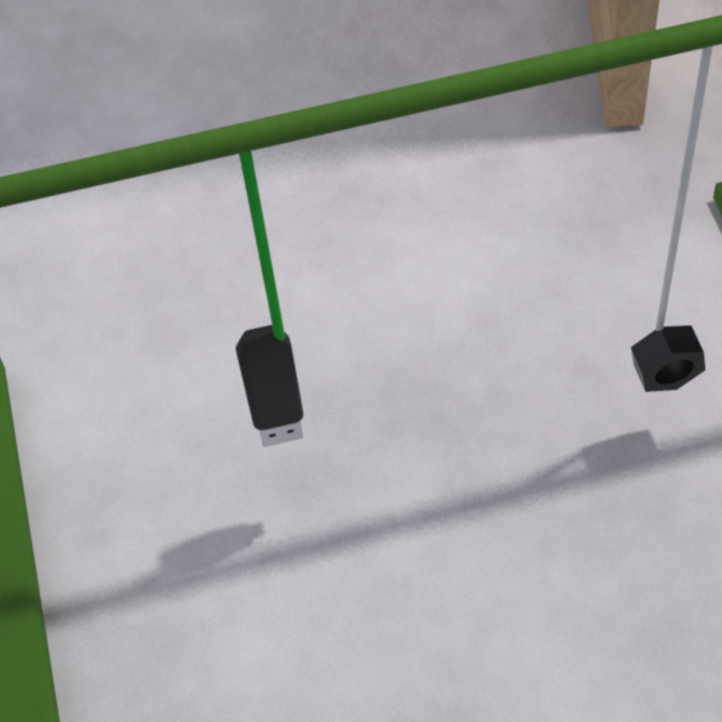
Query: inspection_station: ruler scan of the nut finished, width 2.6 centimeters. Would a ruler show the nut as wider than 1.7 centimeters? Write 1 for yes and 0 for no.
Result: 1
